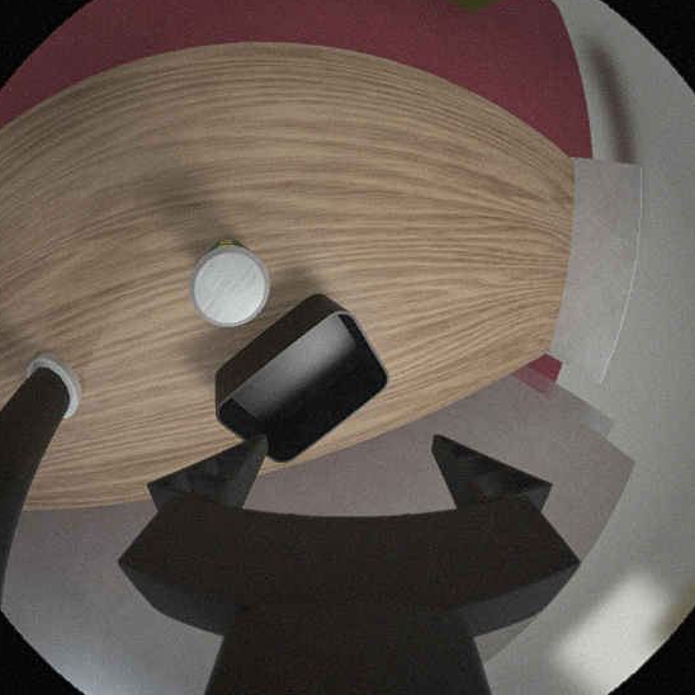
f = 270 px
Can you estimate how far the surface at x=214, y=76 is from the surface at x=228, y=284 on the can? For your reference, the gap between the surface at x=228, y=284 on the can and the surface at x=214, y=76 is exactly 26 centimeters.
26 centimeters

